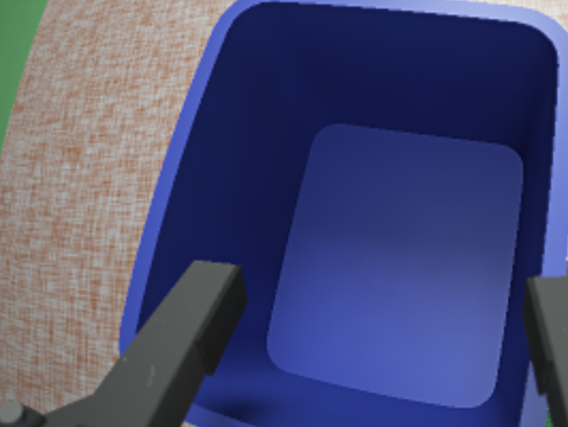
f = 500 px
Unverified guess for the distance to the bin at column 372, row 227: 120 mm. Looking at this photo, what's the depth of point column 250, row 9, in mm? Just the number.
135

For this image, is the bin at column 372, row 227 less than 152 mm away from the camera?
No.

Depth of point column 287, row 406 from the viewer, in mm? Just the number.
133

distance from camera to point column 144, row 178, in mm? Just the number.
244

